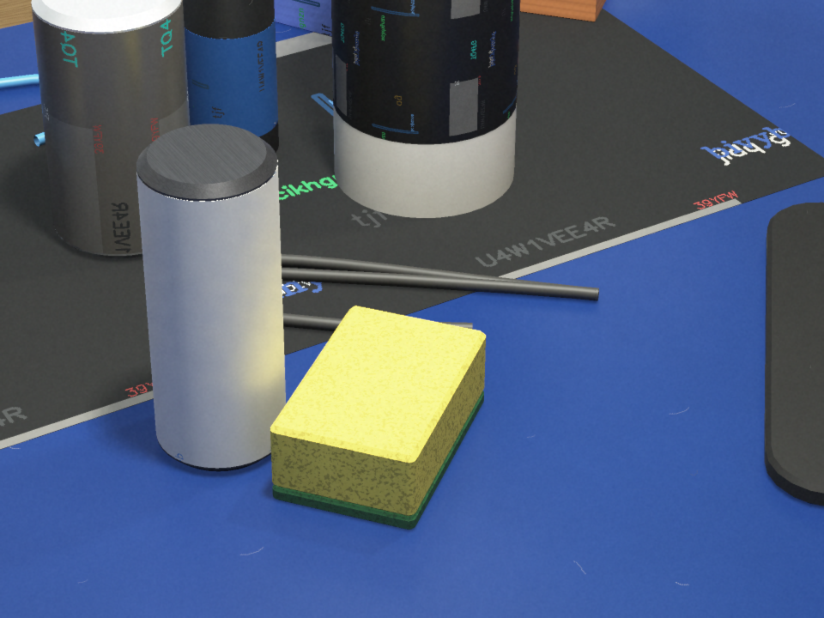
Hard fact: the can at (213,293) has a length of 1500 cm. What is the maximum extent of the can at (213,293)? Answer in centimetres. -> It looks closer to 13.9 cm, so I'd double-check that 1500 cm.
